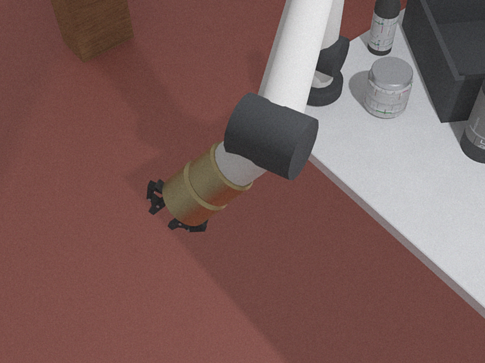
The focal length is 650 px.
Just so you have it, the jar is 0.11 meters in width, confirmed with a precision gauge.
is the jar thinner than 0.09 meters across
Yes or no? no
